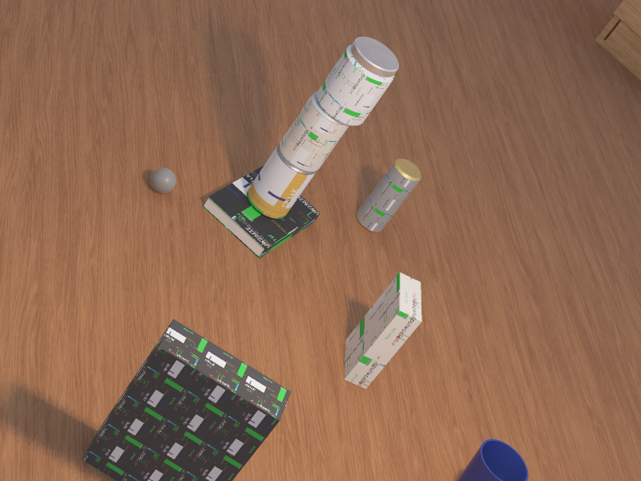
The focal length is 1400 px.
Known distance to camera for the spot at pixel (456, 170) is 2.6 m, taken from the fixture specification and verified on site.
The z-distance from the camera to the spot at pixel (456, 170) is 2.6 m.
